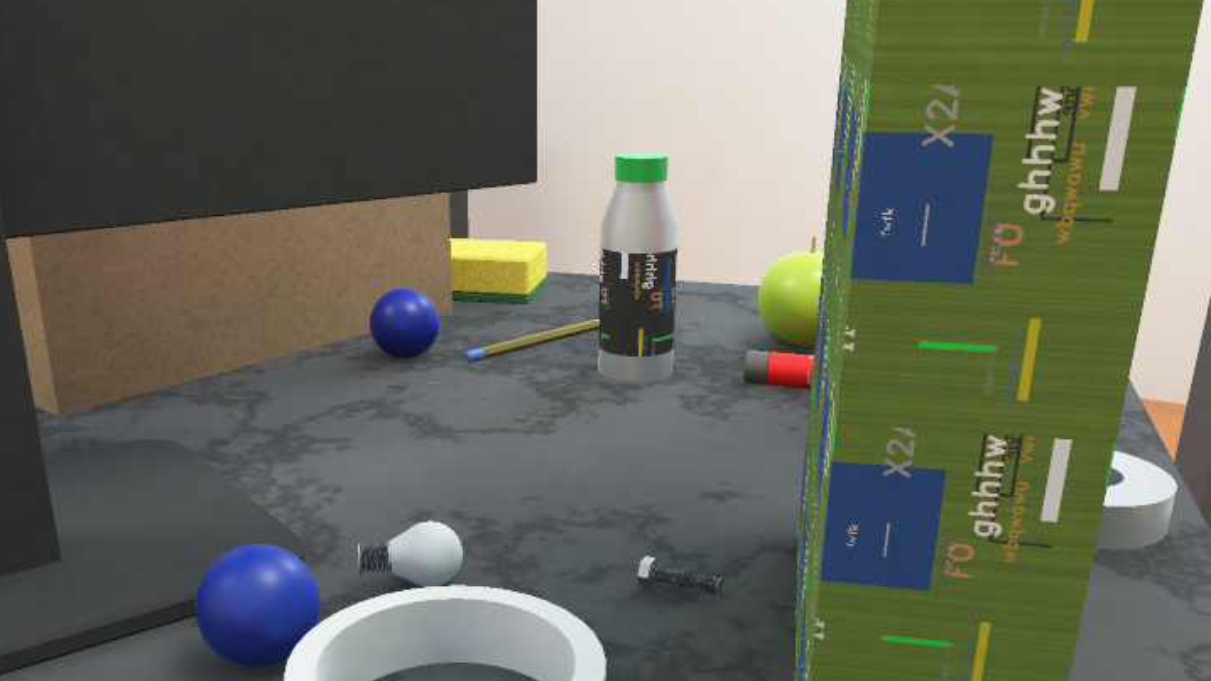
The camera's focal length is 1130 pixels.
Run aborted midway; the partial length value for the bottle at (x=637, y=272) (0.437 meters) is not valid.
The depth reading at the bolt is 0.42 meters.
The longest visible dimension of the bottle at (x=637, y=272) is 0.128 meters.
